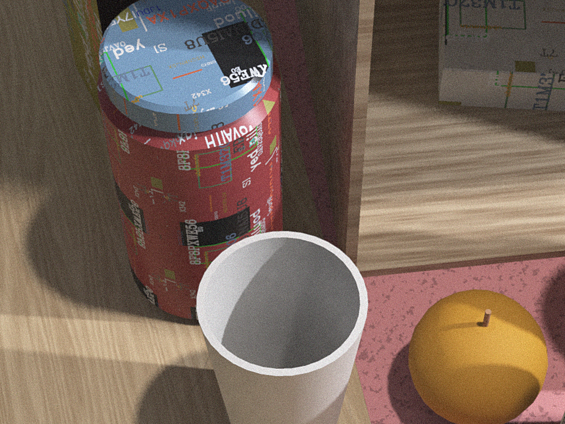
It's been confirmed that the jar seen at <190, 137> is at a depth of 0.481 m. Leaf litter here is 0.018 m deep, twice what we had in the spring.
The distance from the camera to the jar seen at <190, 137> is 0.481 m.
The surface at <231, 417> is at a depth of 0.521 m.
